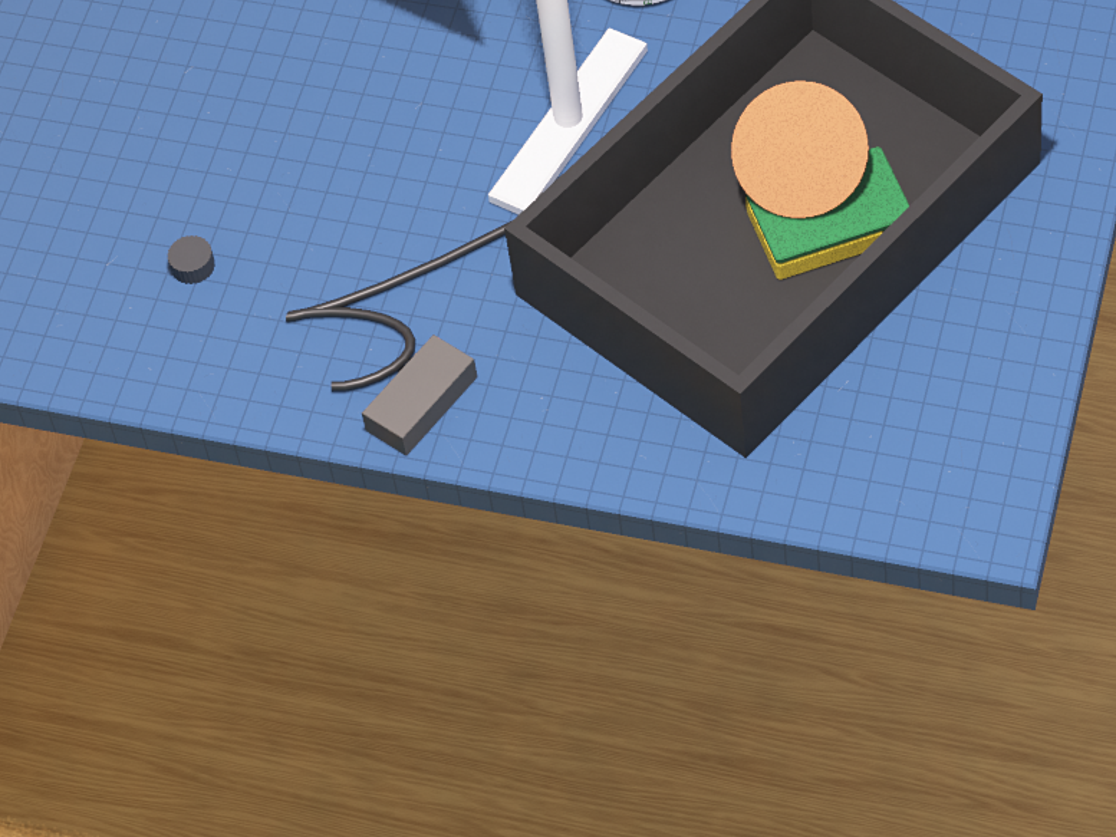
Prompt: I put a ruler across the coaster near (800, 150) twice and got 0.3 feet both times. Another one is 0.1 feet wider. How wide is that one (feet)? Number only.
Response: 0.4

